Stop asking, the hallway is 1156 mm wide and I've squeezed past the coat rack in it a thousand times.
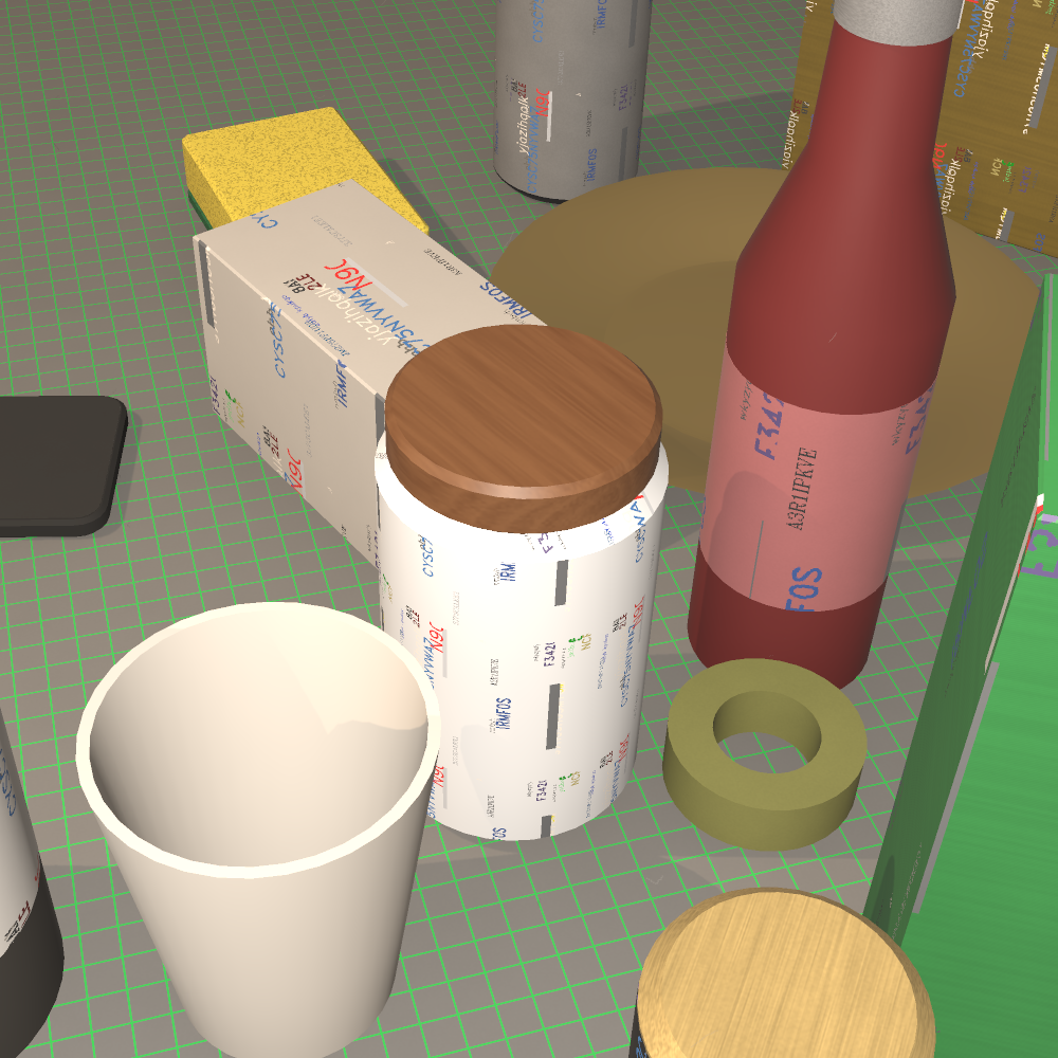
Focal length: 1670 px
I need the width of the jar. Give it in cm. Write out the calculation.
Distance ≈ 43.9 cm
Endpoints: (379, 582), (655, 582)
Apparent size = 655 - 379 = 276 px
Real size = distance · apparent size / focal length = 43.9 · 276 / 1670 = 7.3 cm
